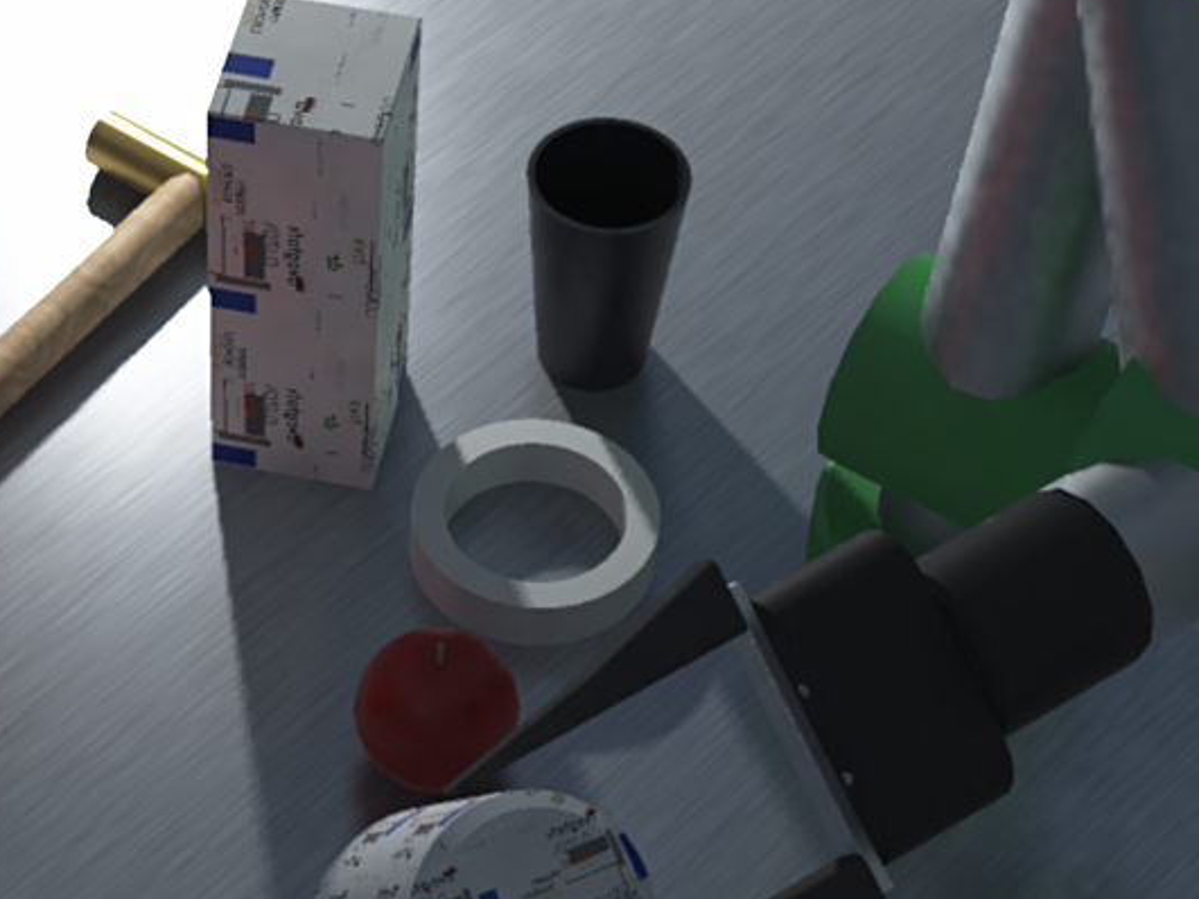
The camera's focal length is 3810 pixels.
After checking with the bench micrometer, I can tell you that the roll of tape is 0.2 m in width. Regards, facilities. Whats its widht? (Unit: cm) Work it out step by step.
True span ~ 20.0 cm (as stated)
So the width is 20.0 cm.
